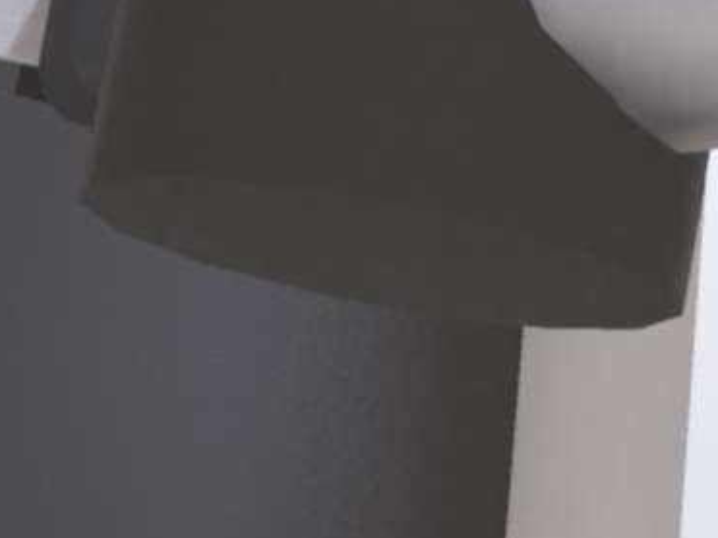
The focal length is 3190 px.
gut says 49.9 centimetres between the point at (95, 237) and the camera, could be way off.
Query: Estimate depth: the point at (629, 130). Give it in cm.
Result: Approximately 44.1 centimetres.
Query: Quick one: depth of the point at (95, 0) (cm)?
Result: Approximately 60.4 centimetres.
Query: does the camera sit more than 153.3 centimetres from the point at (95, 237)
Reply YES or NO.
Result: YES.
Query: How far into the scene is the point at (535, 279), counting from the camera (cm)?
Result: It's 46.3 centimetres away.
